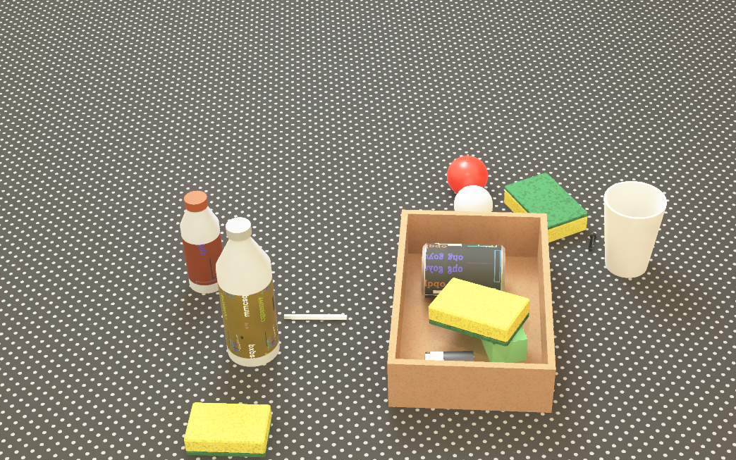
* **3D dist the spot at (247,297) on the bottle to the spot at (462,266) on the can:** 0.29 m
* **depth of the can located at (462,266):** 1.56 m
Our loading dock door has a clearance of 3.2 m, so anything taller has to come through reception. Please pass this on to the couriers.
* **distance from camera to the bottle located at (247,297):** 1.45 m
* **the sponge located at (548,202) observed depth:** 1.72 m
